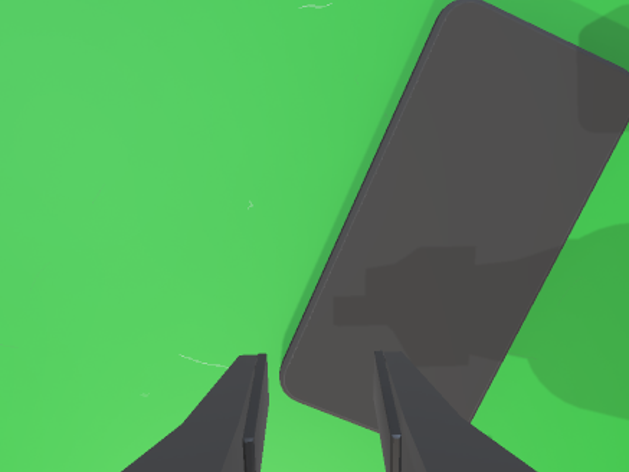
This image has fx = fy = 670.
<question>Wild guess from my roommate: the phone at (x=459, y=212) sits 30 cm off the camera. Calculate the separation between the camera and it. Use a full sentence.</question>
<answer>The phone at (x=459, y=212) is at a depth of 22.5 cm.</answer>
